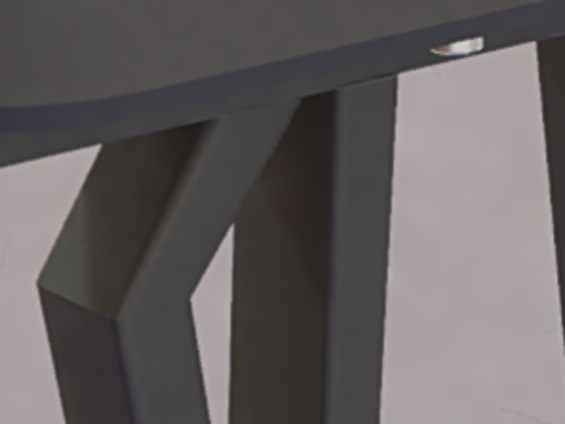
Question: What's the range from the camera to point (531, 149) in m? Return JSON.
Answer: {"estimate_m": 0.594}

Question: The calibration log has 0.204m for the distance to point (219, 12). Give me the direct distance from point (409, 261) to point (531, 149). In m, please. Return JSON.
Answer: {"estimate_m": 0.041}

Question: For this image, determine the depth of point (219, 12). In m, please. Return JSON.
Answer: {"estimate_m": 0.204}

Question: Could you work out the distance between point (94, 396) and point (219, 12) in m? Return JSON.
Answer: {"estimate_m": 0.047}

